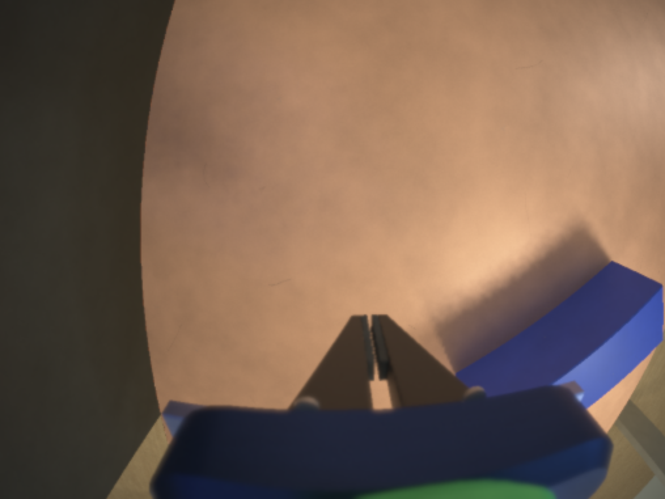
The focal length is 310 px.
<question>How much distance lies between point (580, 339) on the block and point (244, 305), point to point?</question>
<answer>22.2 centimetres</answer>
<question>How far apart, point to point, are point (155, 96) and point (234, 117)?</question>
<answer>6.2 centimetres</answer>
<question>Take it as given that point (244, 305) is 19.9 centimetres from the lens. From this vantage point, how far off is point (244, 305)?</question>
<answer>19.9 centimetres</answer>
